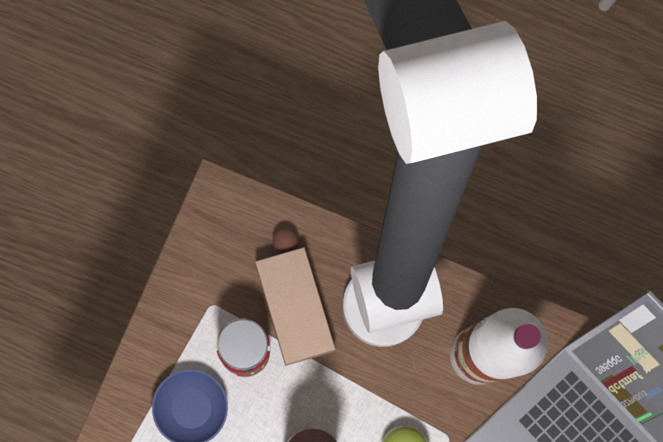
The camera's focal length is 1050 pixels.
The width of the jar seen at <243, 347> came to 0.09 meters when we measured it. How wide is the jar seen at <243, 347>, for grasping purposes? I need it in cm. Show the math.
True size ≈ 9.0 cm (your figure)
There's nothing to calculate: the width is 9.0 cm.
